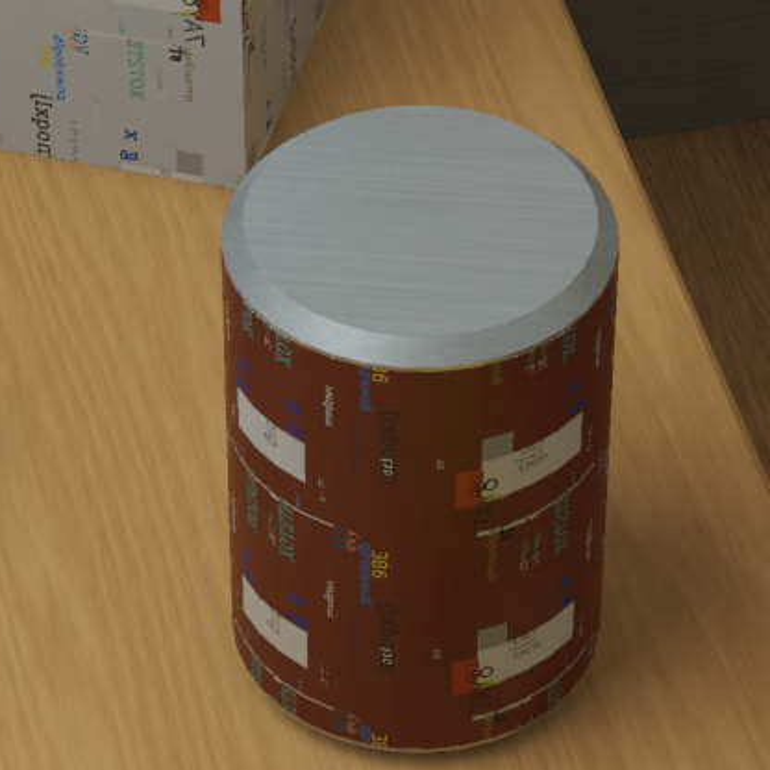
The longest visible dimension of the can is 126 mm.
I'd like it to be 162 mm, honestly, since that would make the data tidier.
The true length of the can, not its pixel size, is 126 mm.
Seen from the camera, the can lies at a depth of 828 mm.
